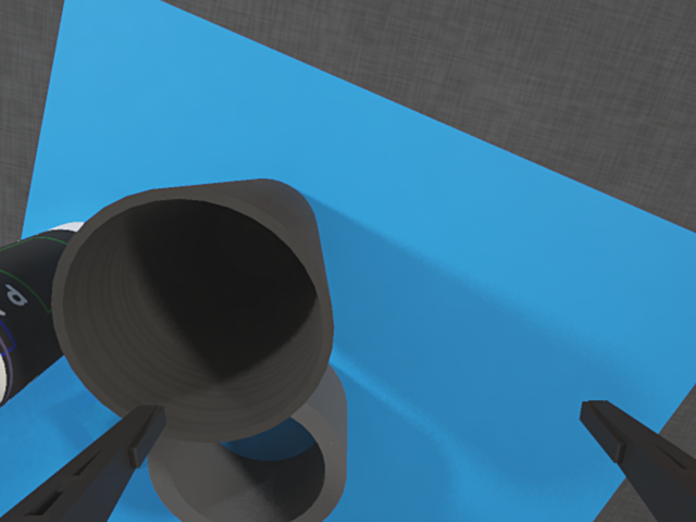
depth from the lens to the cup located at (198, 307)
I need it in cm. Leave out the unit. 18.5
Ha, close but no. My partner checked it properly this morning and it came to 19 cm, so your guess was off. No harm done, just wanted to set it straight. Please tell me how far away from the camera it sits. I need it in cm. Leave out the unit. 19
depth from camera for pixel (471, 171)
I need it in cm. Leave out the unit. 22.3
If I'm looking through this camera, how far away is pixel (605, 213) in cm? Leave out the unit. 23
